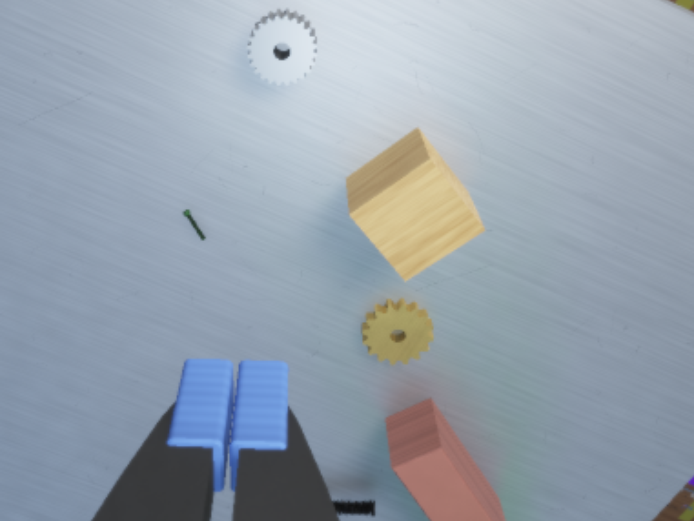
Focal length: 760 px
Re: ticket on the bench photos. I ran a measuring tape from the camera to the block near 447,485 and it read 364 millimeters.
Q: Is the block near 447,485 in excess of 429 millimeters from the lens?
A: no
